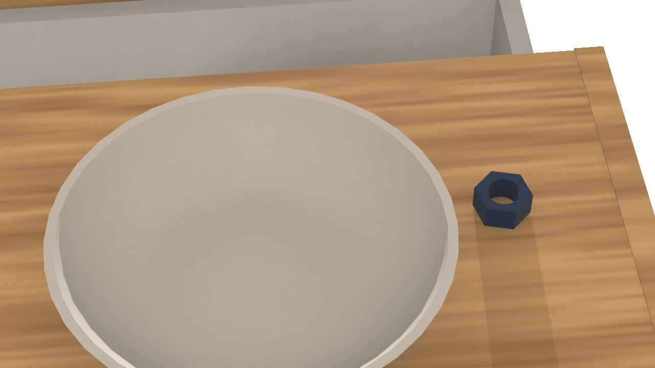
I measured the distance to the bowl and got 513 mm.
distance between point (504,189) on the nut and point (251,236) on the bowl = 88 mm
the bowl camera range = 513 mm
